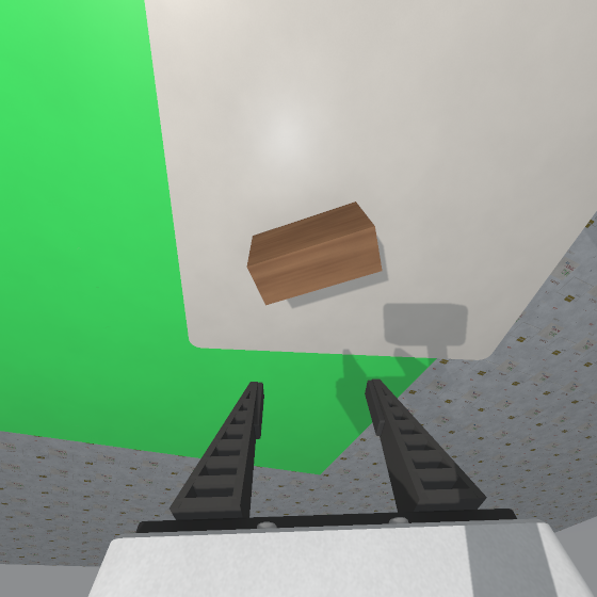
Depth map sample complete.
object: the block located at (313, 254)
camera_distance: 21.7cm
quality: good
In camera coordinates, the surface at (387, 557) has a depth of 6.4cm.
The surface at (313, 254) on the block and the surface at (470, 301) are 22.9cm apart.
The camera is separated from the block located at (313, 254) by 21.7cm.
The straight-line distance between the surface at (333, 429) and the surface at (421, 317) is 25.8cm.
